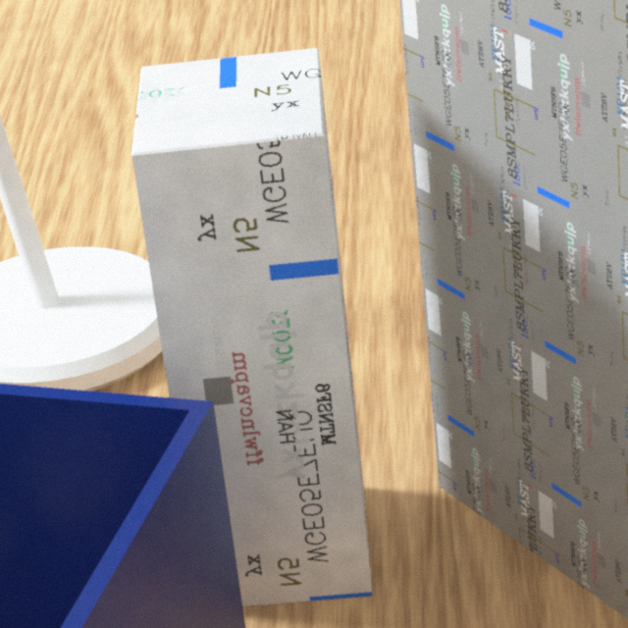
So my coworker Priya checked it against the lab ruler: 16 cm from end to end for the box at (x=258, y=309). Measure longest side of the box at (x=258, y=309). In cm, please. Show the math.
Physical size ≈ 16.0 cm (given)
There's nothing to calculate: the length is 16.0 cm.
